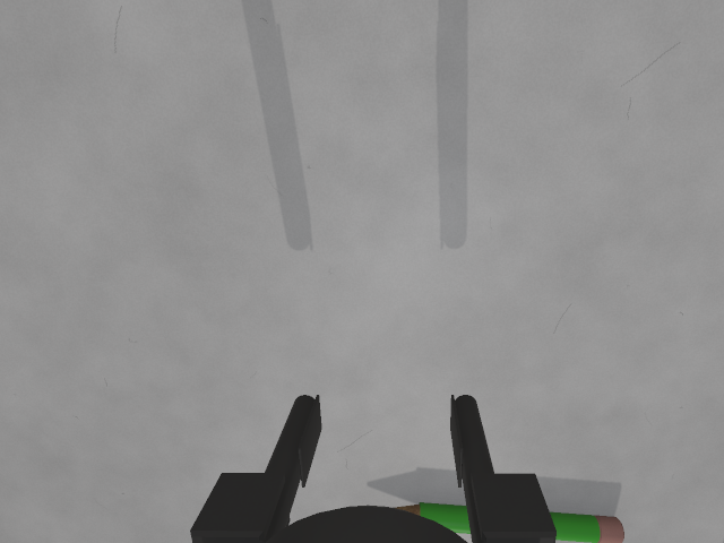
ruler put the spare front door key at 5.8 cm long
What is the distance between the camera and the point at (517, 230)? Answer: 17.4 cm
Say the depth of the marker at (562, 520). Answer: 21.8 cm
